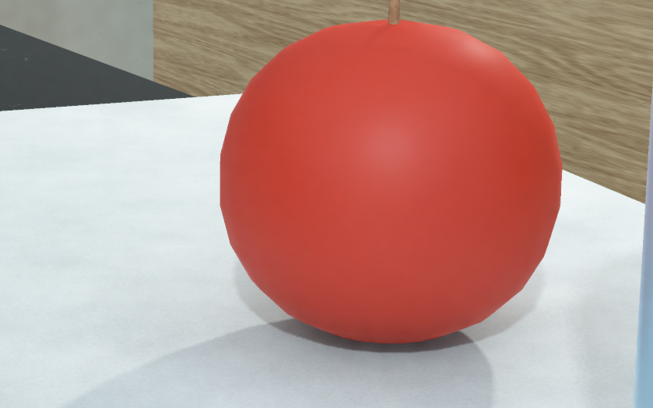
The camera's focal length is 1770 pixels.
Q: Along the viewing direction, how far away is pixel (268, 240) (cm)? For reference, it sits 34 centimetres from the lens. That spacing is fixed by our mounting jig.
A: 34 cm
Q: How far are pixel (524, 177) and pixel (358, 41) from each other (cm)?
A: around 4.2 cm
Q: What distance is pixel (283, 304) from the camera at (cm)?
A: around 35.1 cm
